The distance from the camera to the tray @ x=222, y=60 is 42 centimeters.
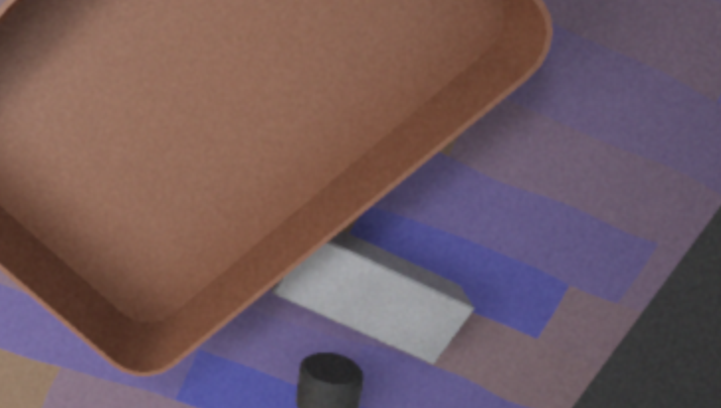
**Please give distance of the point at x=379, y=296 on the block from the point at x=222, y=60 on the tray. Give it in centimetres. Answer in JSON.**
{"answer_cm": 15.9}

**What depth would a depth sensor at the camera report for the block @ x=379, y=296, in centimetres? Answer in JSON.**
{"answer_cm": 46.2}

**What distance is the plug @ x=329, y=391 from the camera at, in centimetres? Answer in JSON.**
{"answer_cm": 47.1}

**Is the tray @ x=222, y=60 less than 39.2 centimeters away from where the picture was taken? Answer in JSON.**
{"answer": false}

